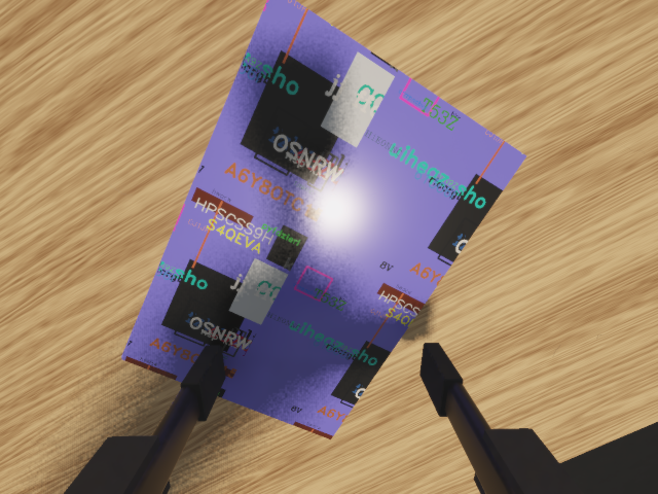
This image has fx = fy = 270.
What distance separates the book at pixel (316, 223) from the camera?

around 13 cm

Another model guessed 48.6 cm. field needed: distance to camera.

around 13 cm

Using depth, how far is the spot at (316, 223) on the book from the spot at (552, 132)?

around 14 cm

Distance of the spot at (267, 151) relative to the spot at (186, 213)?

around 4.8 cm

